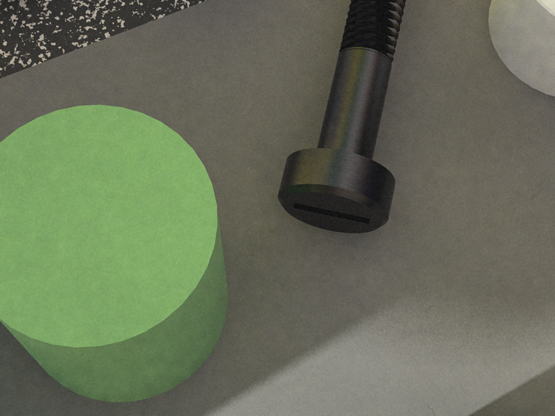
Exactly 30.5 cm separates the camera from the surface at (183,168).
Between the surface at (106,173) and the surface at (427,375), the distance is 13.3 cm.
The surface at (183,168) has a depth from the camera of 30.5 cm.
